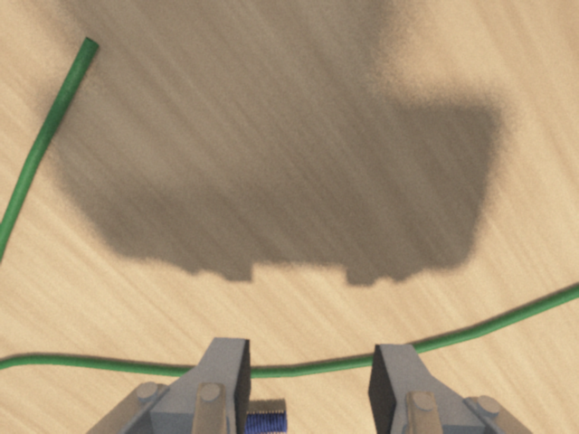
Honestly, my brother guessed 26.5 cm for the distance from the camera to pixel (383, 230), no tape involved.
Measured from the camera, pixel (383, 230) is 12.9 cm away.
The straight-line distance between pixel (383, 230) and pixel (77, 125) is 12.2 cm.
